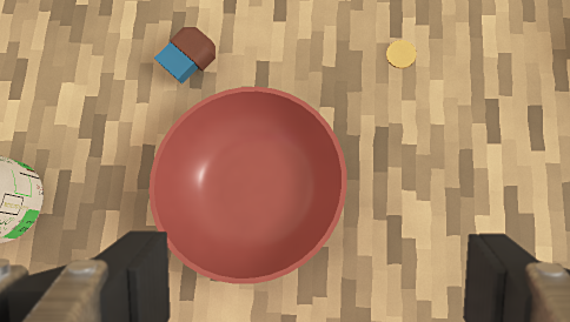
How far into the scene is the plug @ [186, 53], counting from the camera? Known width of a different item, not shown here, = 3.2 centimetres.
I'd estimate 34.7 centimetres.

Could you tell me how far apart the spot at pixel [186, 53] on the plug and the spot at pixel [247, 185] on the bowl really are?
~9.4 centimetres

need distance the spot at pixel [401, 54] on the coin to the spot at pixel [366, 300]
Roughly 15.8 centimetres.

